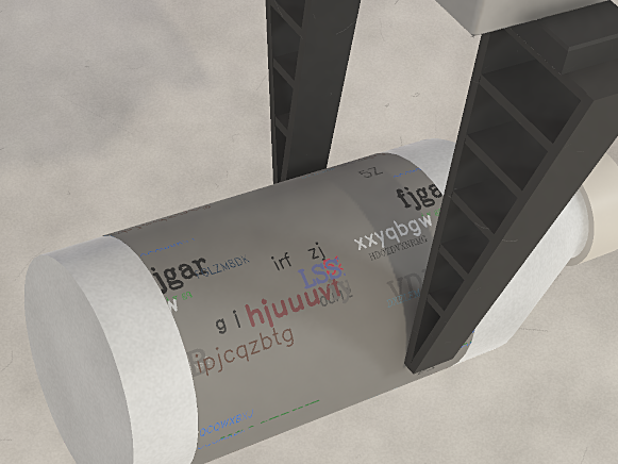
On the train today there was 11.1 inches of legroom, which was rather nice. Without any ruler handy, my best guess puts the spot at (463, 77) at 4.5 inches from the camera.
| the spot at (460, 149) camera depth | 11.9 inches. |
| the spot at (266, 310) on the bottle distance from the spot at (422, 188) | 2 inches. |
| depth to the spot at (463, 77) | 23.8 inches. |
